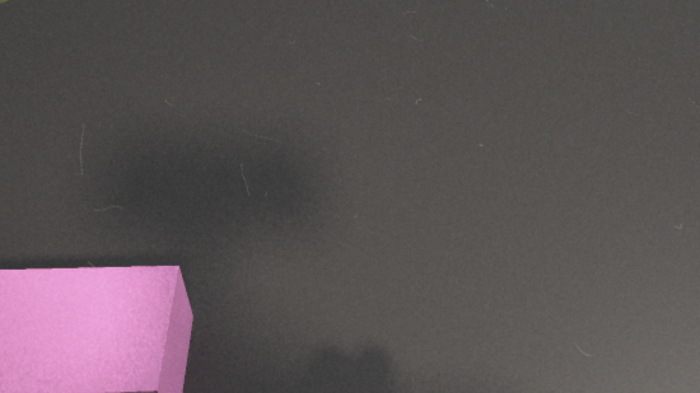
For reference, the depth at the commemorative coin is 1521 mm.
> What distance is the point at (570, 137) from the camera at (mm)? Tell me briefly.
Estimated at 262 mm.
